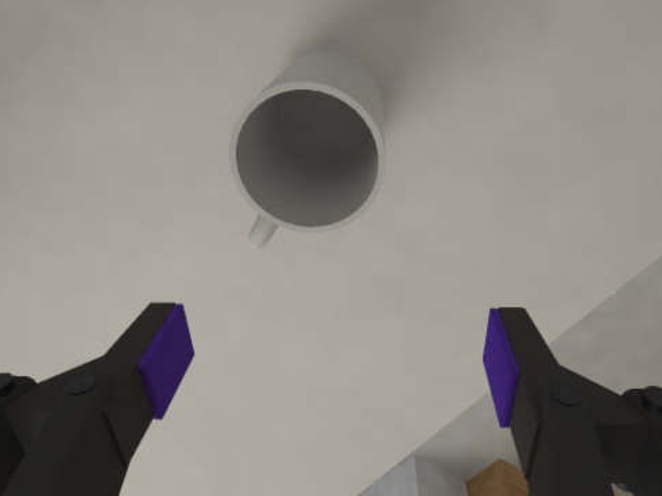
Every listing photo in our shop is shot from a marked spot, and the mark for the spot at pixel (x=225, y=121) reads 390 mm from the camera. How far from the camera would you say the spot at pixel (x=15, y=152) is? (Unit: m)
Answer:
roughly 0.418 m
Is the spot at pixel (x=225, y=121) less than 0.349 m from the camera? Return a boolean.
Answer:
false
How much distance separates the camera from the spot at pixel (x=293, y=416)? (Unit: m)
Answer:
roughly 0.545 m
